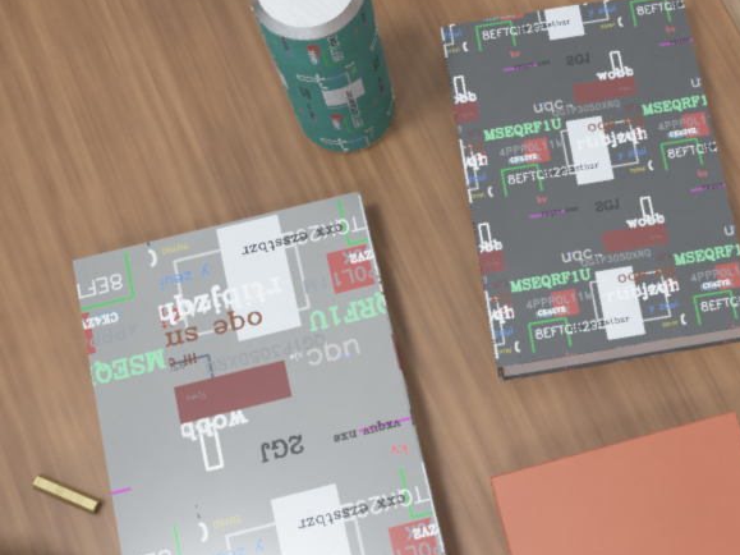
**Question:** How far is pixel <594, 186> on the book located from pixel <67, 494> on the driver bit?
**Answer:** 304mm

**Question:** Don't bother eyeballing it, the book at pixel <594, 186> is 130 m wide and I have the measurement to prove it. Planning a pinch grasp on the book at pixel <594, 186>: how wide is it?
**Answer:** It looks closer to 128mm, so I'd double-check that 130 m.

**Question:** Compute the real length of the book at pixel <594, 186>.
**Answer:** 189mm

